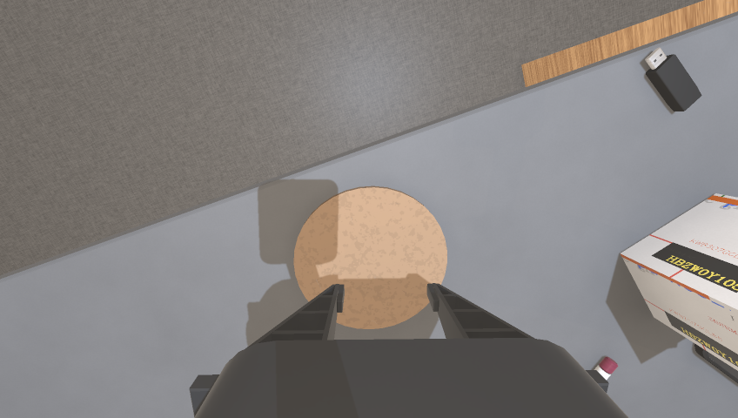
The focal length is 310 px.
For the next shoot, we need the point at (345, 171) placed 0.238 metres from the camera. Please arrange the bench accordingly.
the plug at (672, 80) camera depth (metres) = 0.16
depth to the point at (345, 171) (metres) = 0.17
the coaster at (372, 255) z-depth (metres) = 0.18
